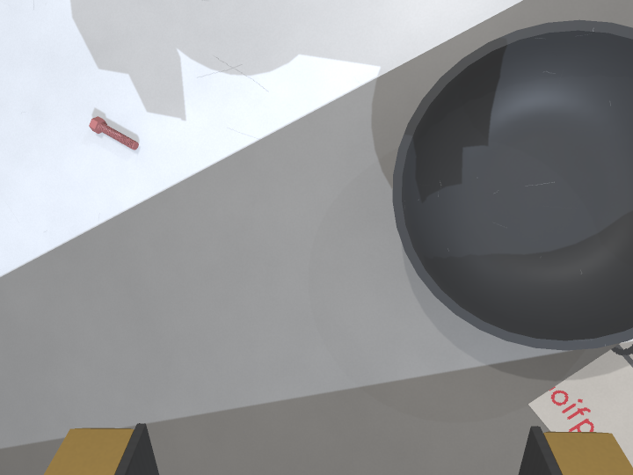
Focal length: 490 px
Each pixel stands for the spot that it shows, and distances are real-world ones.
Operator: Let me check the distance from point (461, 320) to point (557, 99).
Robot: 3.3 inches.
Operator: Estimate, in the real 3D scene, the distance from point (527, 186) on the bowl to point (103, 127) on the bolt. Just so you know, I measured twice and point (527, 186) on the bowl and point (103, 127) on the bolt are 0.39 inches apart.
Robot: I think there's been a mix-up: it looks like 7.1 inches, not 0.39 inches.
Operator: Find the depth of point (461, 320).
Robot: 7.3 inches.
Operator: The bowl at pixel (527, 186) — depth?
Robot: 6.8 inches.
